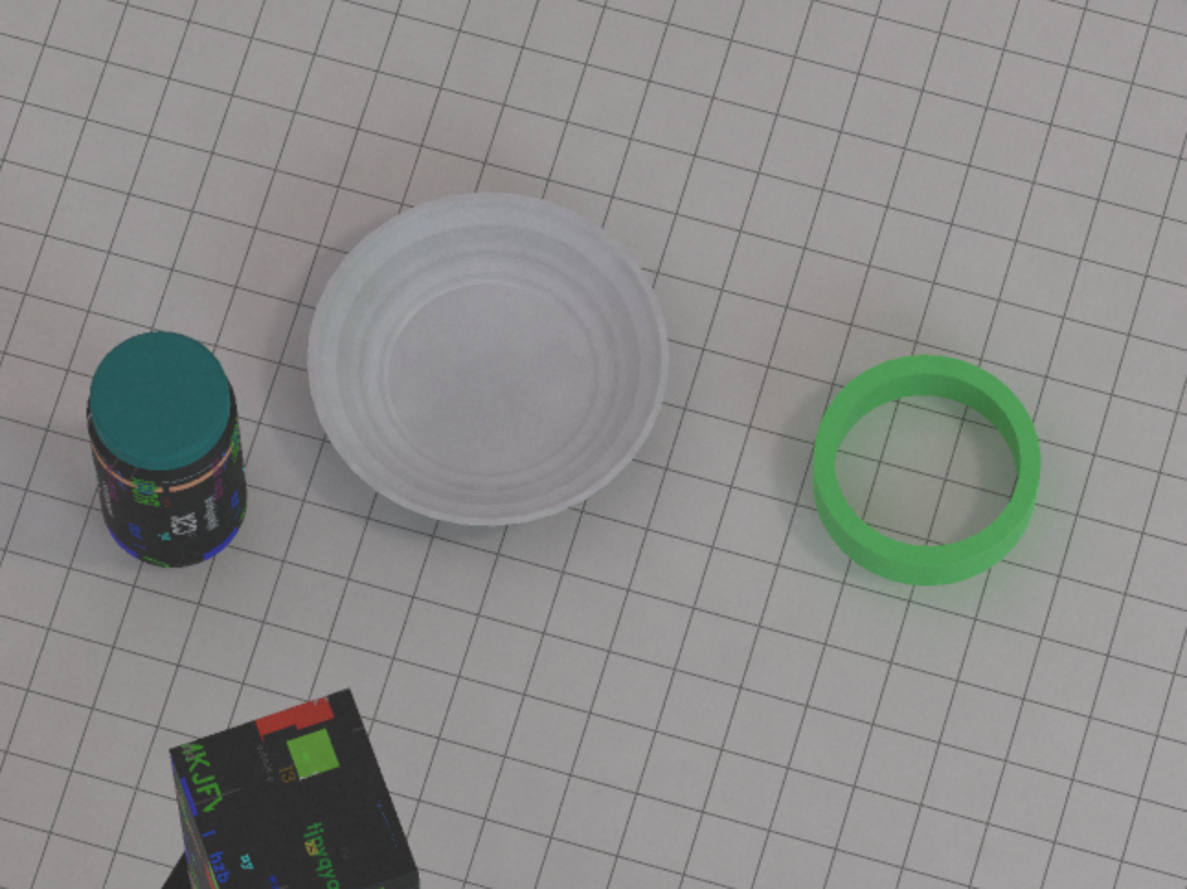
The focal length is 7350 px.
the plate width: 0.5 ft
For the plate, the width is 0.5 ft.
